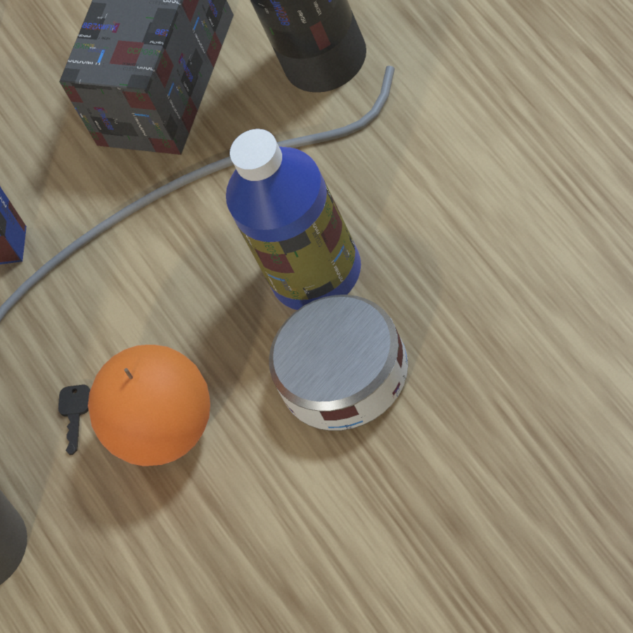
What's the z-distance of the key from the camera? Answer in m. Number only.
1.78
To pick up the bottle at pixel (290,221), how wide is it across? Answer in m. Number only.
0.06
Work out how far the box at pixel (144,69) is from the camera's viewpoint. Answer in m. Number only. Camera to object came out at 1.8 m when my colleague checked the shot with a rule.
1.8
